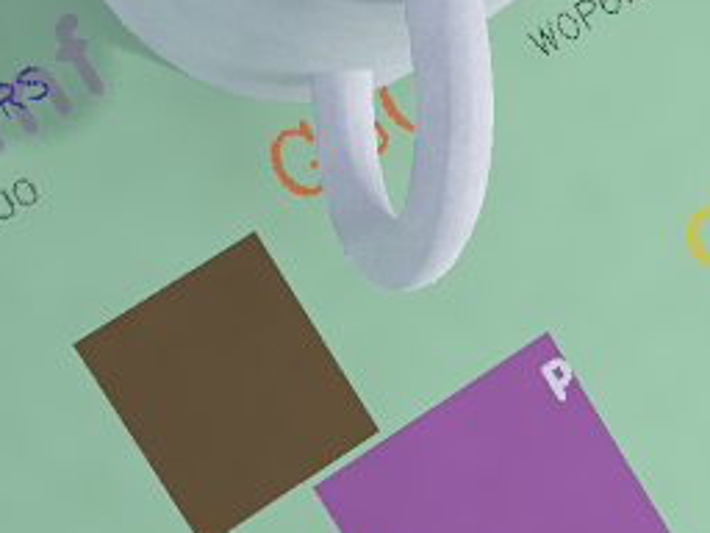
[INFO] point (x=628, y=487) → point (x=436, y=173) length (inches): 4.7
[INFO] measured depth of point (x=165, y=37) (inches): 11.6
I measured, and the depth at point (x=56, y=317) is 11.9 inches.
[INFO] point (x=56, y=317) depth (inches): 11.9
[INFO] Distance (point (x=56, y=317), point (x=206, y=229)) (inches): 1.2
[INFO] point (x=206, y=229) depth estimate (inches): 12.2
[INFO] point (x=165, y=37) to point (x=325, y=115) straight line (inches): 1.3
